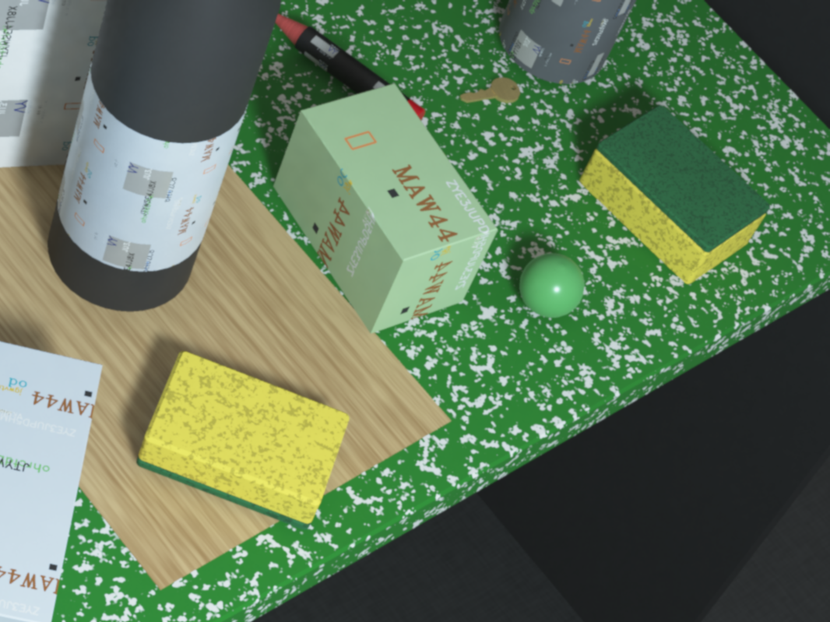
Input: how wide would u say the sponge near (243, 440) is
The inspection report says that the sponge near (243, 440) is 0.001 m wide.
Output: 0.001 m can't be right. It looks like about 0.07 m.
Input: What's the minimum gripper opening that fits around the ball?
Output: 0.04 m.
